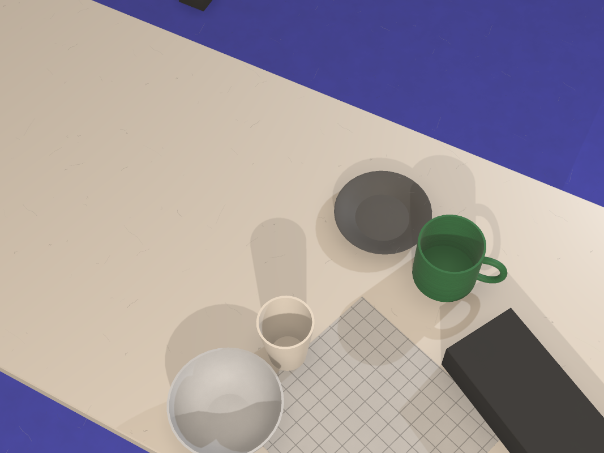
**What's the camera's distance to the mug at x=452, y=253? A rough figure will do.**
51 inches

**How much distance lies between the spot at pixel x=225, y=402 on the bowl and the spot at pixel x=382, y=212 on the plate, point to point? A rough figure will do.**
14 inches

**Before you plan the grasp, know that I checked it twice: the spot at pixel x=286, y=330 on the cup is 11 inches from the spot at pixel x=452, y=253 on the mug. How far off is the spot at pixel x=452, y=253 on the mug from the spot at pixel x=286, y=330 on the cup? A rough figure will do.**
11 inches

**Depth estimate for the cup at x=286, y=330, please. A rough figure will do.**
50 inches

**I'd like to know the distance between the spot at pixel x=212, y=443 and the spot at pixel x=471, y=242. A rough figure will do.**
18 inches

